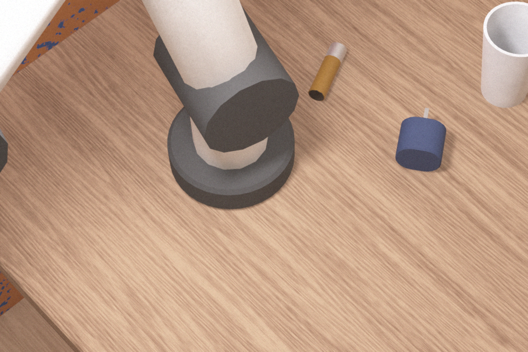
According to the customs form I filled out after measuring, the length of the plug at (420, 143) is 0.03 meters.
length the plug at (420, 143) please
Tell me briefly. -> 0.03 meters.
